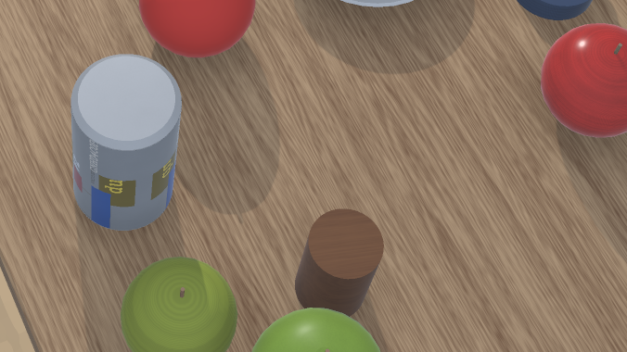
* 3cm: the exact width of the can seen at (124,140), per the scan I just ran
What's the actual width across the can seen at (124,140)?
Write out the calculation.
Real size = 3.0 cm (given)
No estimate is needed, so the answer is 3.0 cm.
